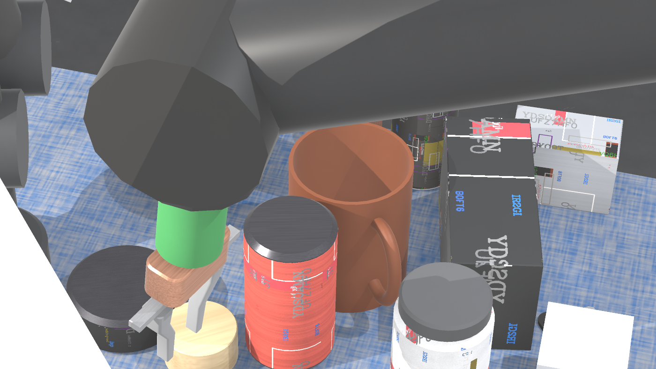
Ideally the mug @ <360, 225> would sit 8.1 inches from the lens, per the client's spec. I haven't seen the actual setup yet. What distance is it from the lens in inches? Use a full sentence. The mug @ <360, 225> has a depth from the camera of 48.9 inches.
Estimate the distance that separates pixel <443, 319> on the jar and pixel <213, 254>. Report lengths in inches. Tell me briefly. Straight-line distance, pixel <443, 319> on the jar to pixel <213, 254>: 7.4 inches.
